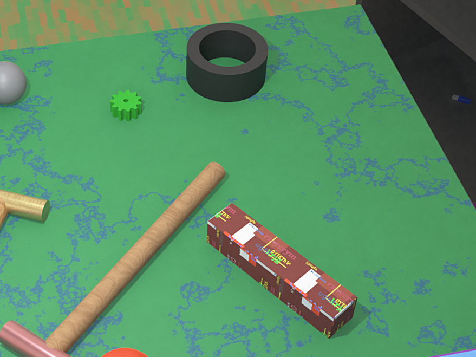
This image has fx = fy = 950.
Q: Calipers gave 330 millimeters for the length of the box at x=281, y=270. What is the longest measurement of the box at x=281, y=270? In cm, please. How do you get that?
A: True size ≈ 33.0 cm (as stated)
So the length is 33.0 cm.
